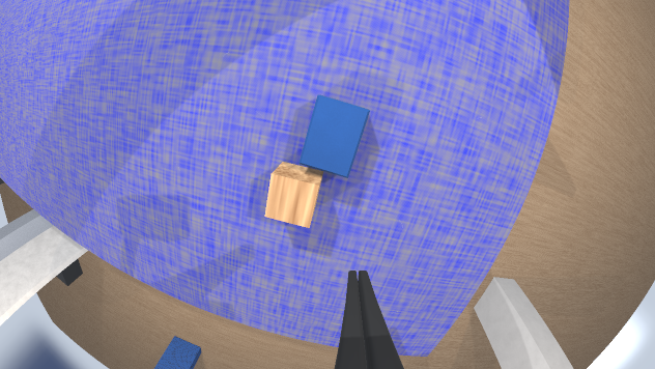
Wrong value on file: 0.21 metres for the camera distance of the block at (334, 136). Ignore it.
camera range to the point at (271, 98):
0.16 metres
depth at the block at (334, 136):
0.143 metres
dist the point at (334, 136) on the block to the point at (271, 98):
0.052 metres
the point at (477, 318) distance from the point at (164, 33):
1.829 metres
